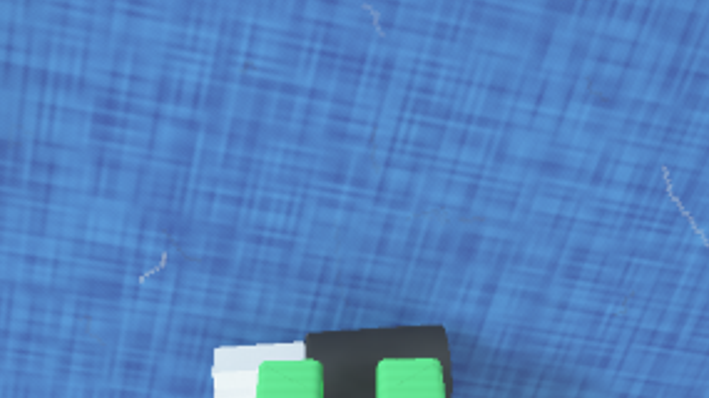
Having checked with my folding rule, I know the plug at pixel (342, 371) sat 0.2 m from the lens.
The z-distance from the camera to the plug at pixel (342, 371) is 0.2 m.
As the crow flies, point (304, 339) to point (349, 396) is 0.019 m.
